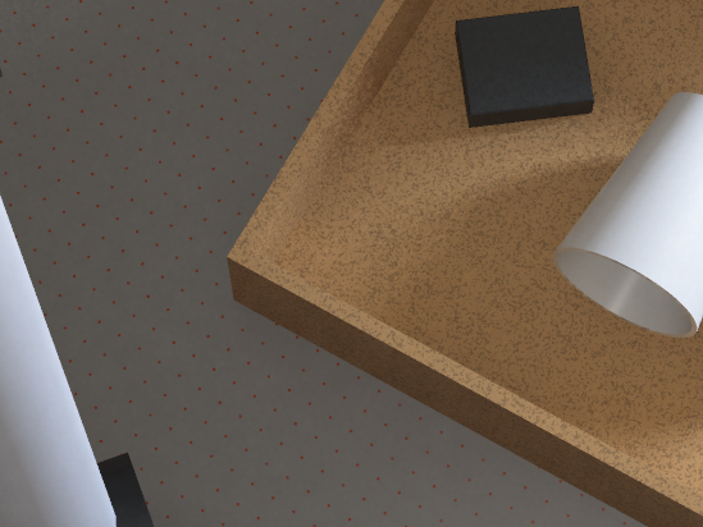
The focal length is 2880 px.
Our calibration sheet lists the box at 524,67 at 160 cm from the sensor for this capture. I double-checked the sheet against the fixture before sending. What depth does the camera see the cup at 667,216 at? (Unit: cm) 151
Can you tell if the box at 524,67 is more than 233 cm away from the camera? No
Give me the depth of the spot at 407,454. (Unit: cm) 156
